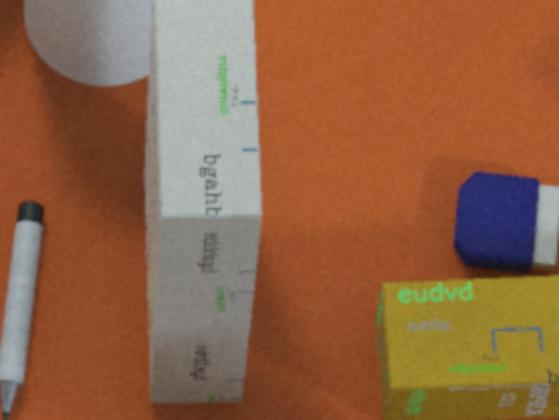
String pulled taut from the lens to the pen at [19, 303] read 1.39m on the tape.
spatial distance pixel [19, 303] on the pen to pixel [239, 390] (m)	0.08
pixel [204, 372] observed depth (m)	1.36
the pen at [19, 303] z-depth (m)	1.39
